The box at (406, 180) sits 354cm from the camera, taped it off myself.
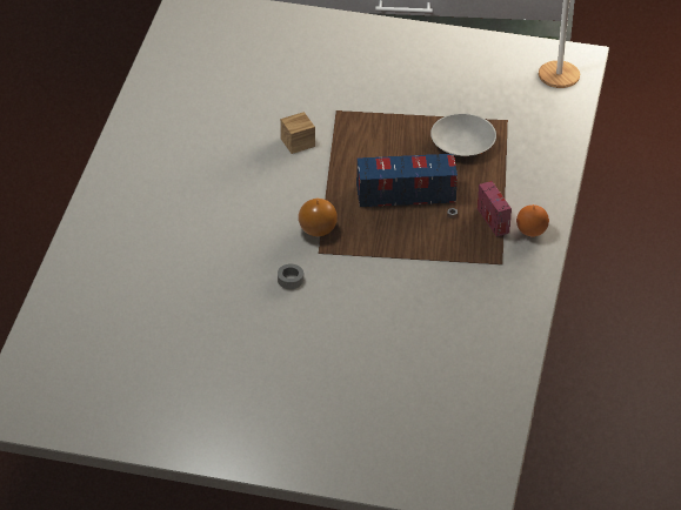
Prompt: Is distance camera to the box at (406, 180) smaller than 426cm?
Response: yes

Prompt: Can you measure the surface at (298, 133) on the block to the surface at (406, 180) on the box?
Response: 22cm

